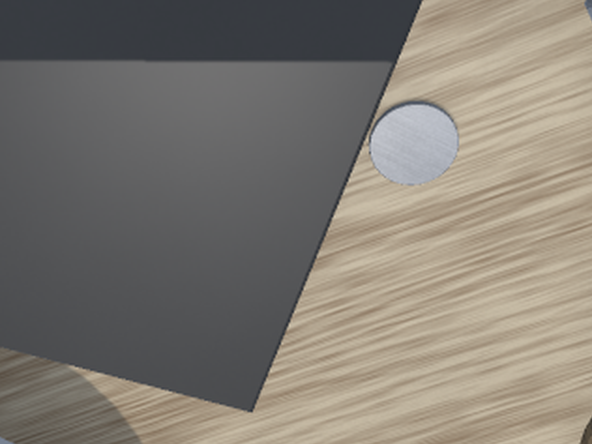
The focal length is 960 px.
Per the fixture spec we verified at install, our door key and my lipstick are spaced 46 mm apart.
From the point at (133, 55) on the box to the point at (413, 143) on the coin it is 87 mm.
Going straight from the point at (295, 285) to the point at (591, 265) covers 98 mm.
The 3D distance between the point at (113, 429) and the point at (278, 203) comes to 124 mm.
